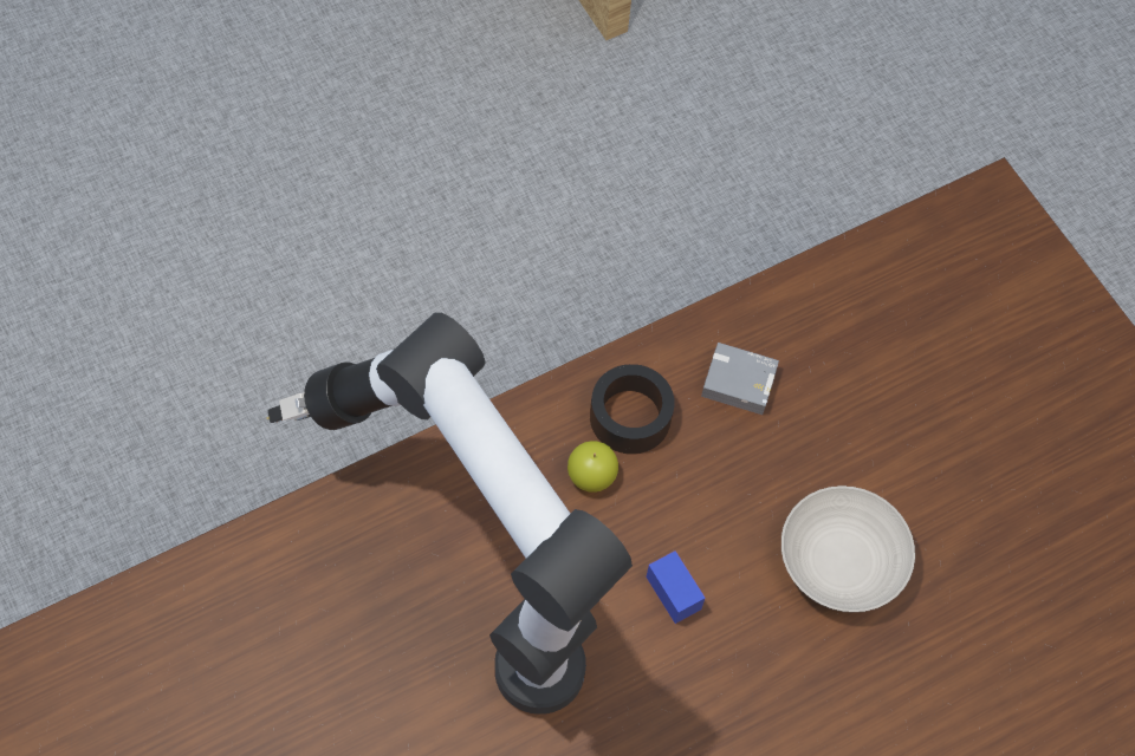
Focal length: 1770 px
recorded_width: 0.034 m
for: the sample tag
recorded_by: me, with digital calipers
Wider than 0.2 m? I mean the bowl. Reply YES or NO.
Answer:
NO
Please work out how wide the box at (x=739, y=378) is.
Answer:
My estimate is 0.08 m.
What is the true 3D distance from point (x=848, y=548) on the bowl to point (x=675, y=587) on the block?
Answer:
Approximately 0.24 m.
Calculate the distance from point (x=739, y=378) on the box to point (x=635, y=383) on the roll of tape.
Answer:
Around 0.14 m.
